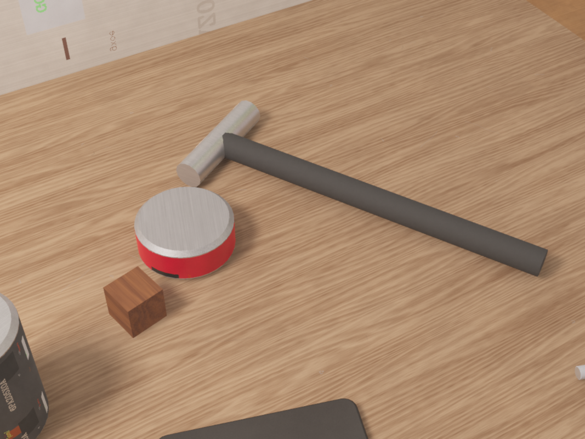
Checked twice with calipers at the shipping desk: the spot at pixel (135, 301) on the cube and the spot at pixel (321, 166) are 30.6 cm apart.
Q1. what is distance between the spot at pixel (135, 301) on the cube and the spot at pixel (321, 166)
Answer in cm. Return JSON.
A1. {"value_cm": 30.6}

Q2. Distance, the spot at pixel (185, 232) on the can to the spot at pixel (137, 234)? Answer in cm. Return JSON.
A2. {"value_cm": 5.5}

